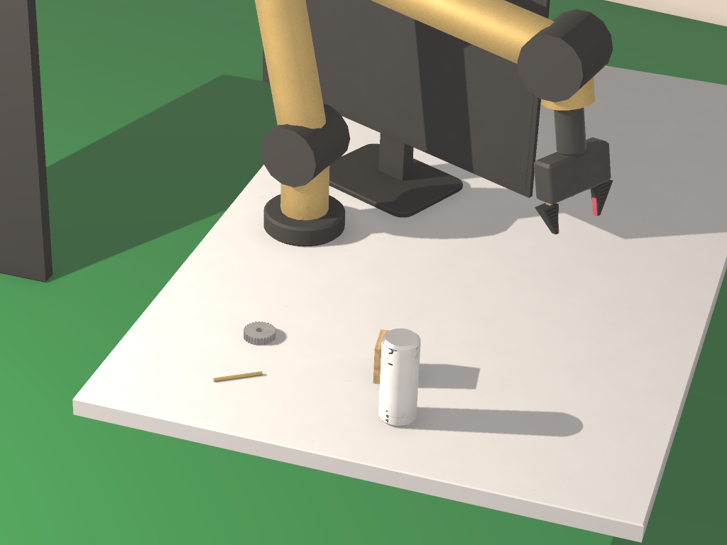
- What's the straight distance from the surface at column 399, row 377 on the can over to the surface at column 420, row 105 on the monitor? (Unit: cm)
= 68
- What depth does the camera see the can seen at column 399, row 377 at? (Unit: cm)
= 253
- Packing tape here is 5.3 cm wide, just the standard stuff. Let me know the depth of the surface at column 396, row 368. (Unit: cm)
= 252
